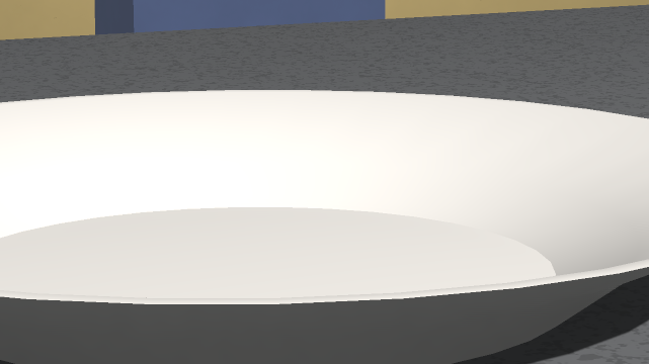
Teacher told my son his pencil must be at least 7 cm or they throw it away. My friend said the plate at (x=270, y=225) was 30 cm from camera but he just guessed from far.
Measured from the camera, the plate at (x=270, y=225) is 38 cm away.
